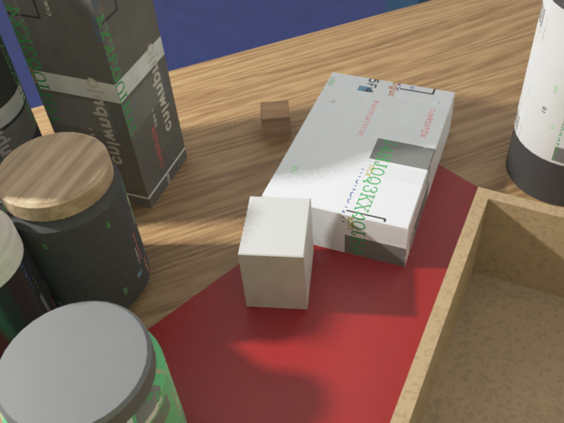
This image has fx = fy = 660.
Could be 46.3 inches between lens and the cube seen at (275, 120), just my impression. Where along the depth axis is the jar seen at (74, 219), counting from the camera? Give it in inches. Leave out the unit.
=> 15.5
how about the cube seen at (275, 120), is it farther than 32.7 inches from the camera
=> no
